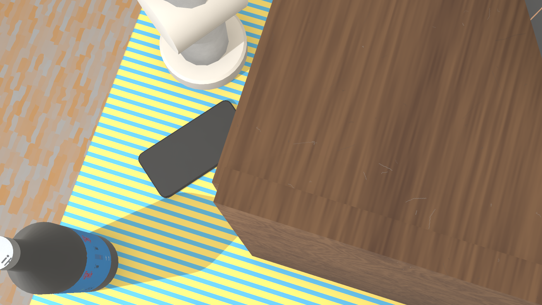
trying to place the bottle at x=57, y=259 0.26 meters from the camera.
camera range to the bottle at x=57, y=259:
0.66 meters
